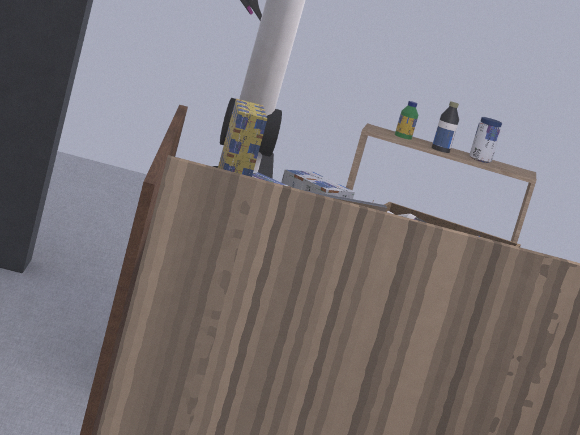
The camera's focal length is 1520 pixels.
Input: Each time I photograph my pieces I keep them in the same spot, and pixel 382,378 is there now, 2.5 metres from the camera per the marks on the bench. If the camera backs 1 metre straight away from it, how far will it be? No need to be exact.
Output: 3.5 metres.
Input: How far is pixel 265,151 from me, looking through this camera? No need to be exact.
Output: 3.3 metres.
